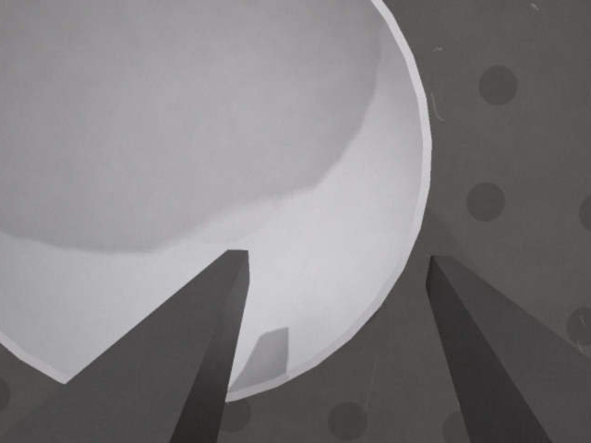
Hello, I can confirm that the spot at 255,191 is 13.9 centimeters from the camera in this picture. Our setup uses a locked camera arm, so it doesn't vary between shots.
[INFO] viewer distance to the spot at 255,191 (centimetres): 13.9
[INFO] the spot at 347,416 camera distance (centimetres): 14.3
